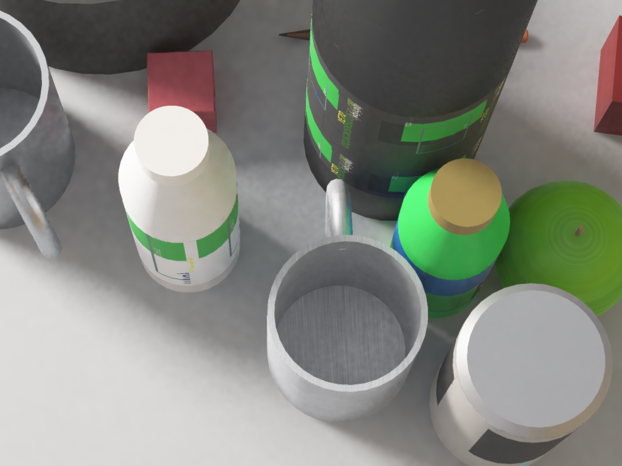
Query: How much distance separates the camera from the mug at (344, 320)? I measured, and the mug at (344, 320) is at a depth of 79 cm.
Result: 79 cm
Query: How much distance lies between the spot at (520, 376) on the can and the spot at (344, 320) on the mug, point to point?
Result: Approximately 14.5 cm
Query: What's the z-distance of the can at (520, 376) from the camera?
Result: Approximately 66.5 cm
